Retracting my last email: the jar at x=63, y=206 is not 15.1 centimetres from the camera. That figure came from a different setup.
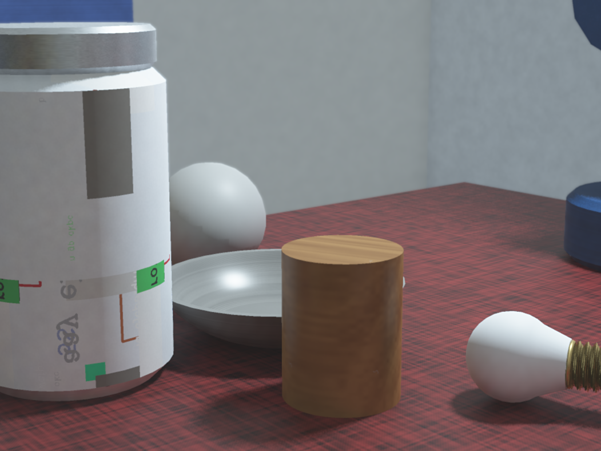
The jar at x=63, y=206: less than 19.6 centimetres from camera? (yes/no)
no

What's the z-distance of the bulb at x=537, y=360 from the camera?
34.7 centimetres

